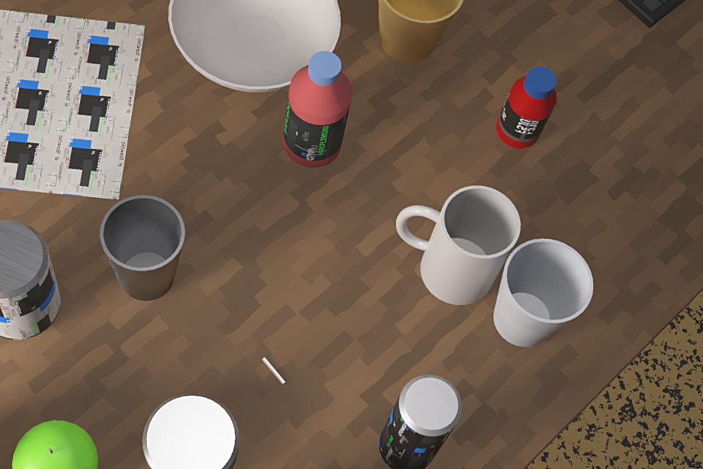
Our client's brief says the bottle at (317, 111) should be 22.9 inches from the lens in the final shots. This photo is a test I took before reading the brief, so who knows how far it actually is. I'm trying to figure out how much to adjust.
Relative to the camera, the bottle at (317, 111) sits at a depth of 44.5 inches.
